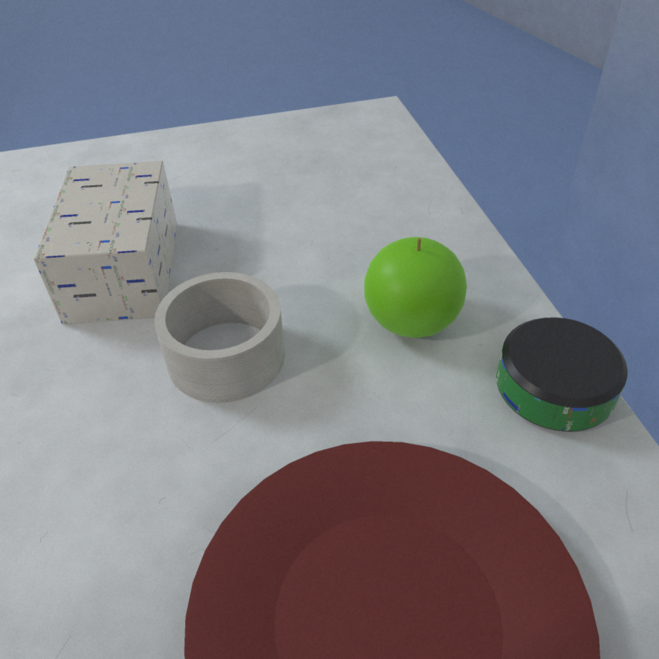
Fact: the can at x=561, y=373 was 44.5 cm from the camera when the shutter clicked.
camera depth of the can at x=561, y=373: 44.5 cm
